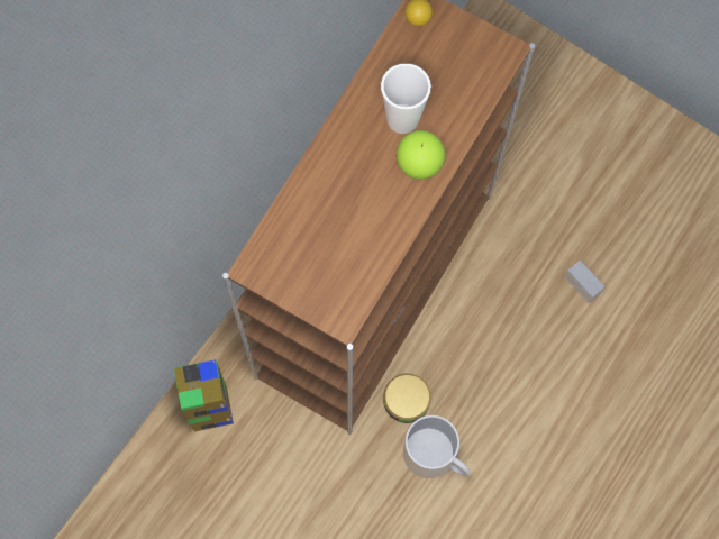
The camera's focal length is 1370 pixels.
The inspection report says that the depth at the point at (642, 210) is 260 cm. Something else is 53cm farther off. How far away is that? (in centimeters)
313
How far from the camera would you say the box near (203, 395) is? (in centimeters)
227
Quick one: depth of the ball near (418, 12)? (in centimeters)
196
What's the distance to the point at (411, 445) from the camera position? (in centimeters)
246
